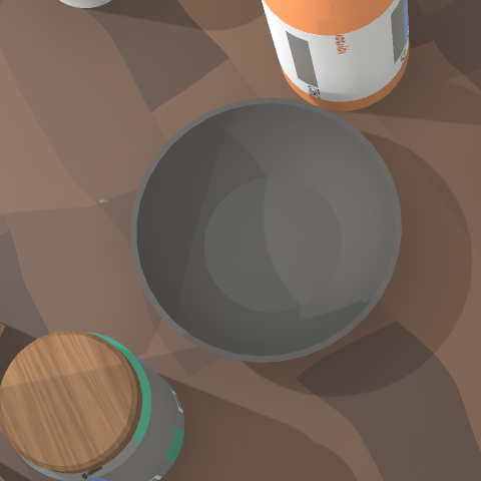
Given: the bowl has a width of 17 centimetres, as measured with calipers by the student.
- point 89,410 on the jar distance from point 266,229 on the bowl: 21.4 centimetres
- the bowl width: 17 centimetres
